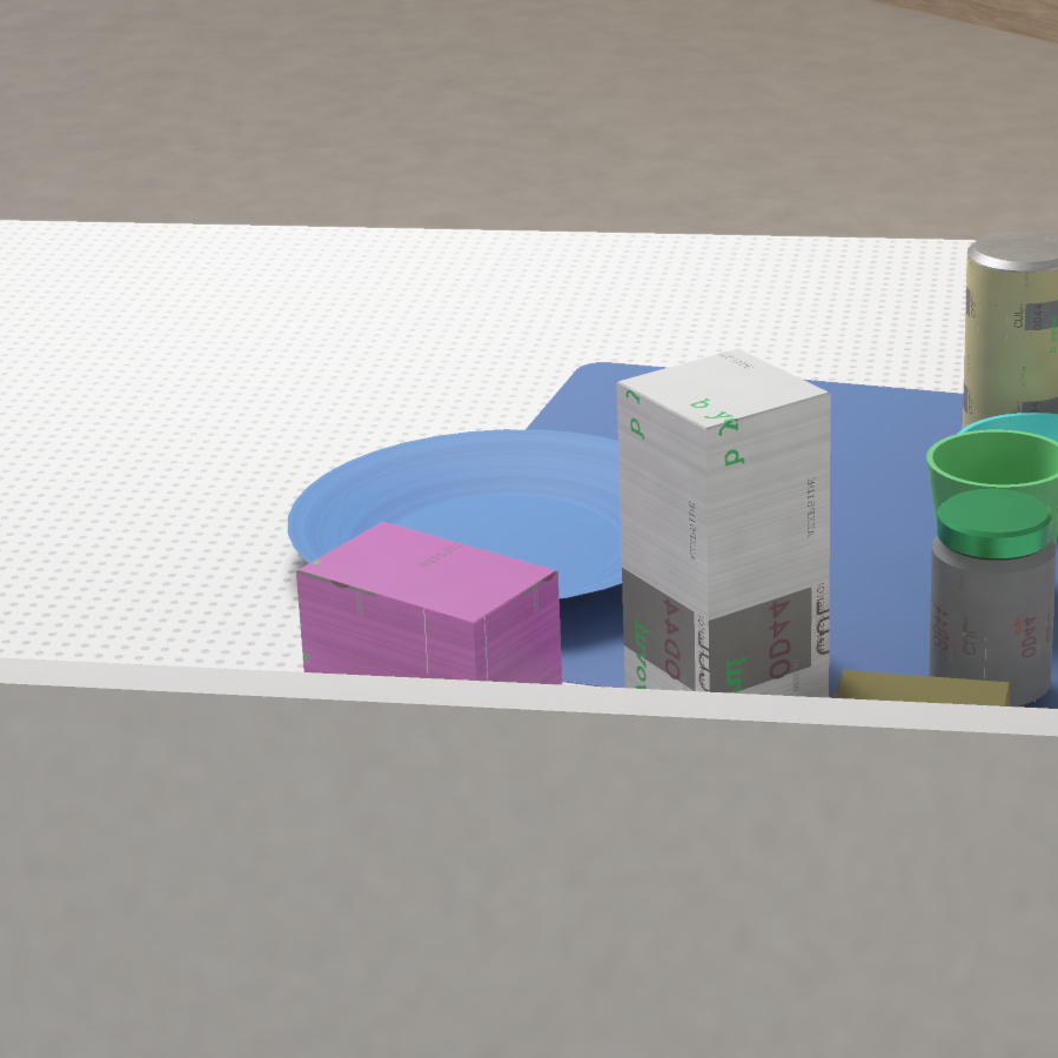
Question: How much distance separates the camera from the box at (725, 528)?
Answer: 1.34 metres.

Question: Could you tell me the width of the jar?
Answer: 0.06 metres.

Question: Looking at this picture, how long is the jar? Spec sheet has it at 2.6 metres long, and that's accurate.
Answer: About 0.09 metres, going by the photo. Is 2.6 metres a typo?

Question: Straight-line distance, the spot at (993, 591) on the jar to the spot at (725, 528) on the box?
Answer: 0.16 metres.

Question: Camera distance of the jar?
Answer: 1.42 metres.

